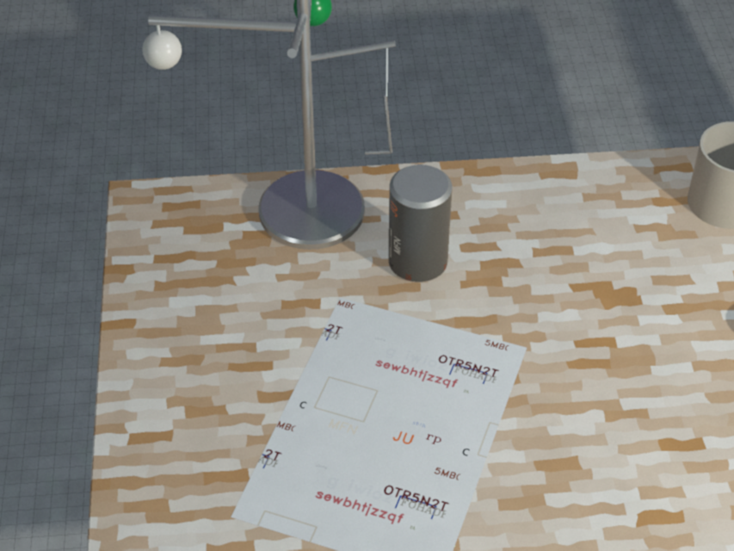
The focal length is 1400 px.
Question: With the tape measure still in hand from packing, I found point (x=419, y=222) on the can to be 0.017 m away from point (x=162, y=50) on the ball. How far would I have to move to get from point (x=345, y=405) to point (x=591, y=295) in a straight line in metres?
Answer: approximately 0.31 m

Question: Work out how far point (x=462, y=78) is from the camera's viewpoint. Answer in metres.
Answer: approximately 2.97 m

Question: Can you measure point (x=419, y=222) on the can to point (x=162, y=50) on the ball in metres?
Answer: About 0.32 m, going by the photo. Is 0.017 m a typo?

